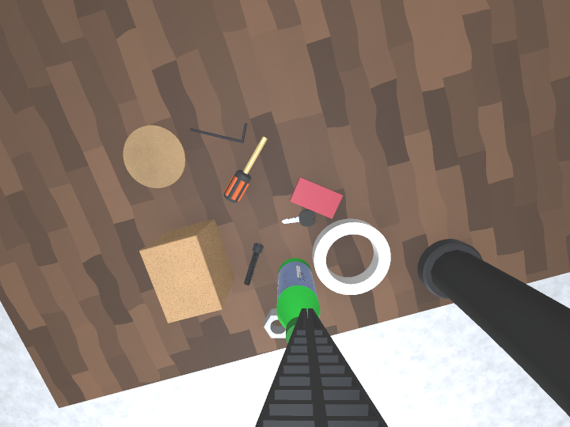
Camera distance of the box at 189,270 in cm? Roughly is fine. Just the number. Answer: 34
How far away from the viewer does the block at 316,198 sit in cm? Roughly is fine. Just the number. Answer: 40
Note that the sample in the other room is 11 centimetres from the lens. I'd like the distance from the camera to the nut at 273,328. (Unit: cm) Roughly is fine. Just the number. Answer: 44
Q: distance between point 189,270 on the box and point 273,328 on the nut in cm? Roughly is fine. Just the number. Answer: 18
